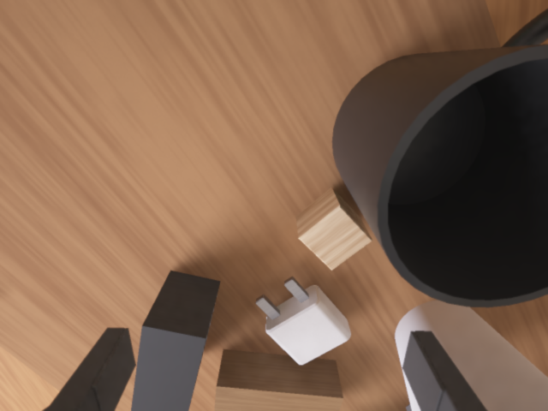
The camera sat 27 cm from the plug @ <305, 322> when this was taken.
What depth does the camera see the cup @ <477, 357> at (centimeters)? 22.5 cm.
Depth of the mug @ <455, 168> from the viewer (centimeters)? 23.8 cm.
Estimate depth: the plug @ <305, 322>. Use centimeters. 27 cm.
